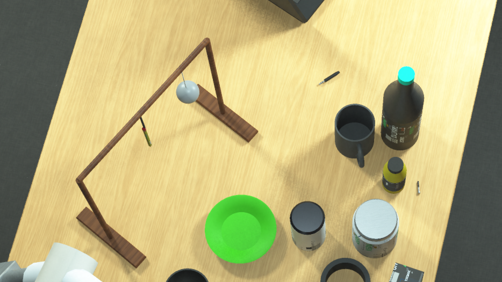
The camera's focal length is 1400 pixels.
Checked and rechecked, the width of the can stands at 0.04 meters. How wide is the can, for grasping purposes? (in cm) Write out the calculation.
Actual size = 4.0 cm (given)
There's nothing to calculate: the width is 4.0 cm.
